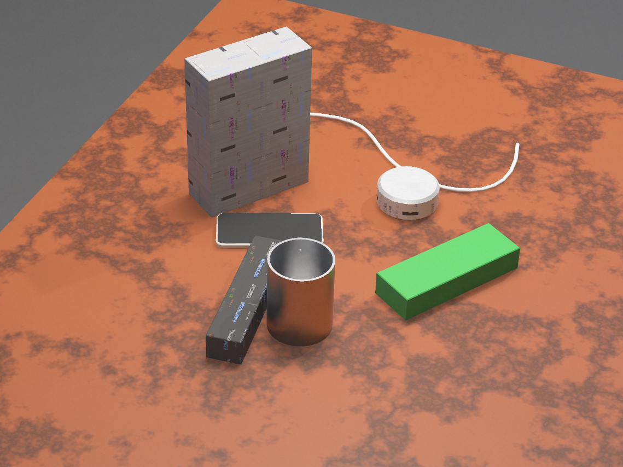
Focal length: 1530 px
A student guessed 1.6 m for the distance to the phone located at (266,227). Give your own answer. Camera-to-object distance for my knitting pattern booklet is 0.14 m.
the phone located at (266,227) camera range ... 2.05 m
